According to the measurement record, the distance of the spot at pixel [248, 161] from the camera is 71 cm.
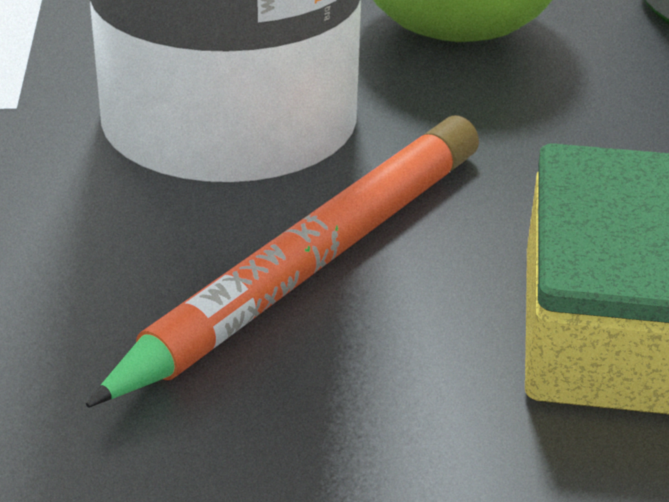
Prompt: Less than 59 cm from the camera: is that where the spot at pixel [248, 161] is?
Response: No

